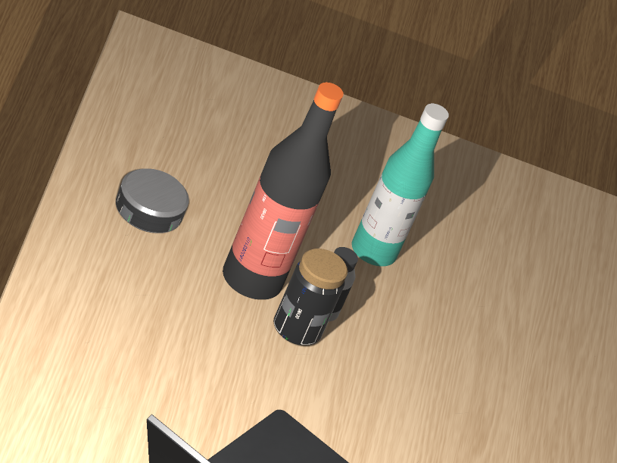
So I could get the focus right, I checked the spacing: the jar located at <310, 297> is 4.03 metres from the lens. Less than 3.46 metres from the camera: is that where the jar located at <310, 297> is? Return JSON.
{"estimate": false}
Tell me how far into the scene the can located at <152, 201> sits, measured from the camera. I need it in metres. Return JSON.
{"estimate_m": 4.16}
